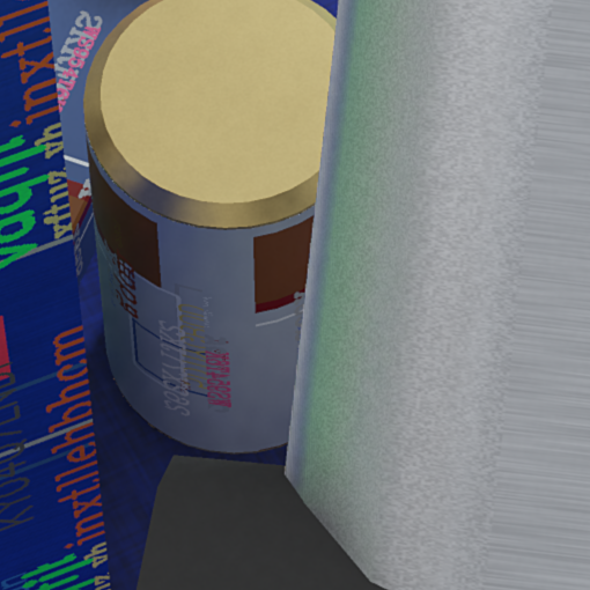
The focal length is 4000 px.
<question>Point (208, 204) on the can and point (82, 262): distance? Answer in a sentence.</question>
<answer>The distance is about 12.9 cm.</answer>
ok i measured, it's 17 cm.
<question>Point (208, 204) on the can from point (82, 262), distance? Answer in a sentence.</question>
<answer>It's 17 cm.</answer>
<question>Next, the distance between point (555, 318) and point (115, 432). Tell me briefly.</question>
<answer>82.8 cm</answer>
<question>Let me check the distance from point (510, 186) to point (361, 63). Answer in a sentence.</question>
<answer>I get 3 cm.</answer>
